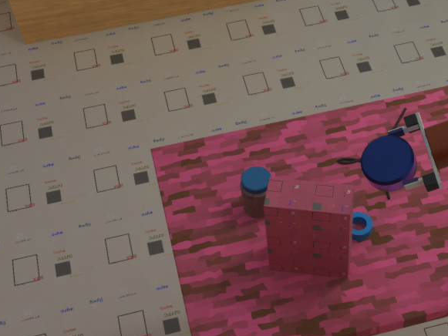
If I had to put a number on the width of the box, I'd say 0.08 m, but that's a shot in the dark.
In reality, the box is 0.15 m wide.
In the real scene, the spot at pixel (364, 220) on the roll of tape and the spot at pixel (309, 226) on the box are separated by 0.21 m, point to point.
